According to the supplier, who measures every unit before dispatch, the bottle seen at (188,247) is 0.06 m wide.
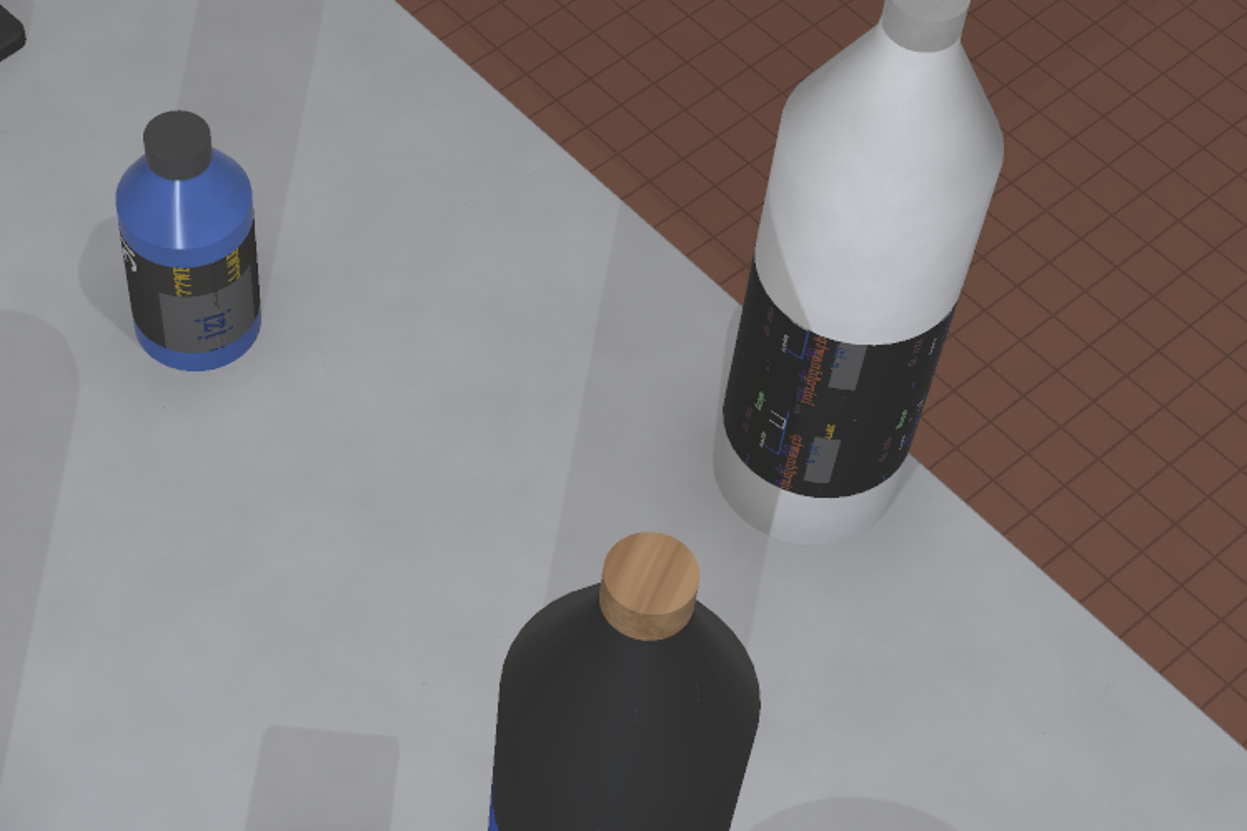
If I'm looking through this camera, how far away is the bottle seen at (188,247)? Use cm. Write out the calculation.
True span = 6.0 cm (from the question)
Edges: (123, 250), (254, 231)
Apparent span = sqrt((254 - 123)^2 + (250 - 231)^2) = 132 px
Focal length: about 2390 px
Distance = focal length * true span / apparent span = 2390 * 6.0 / 132 = 108.6 cm
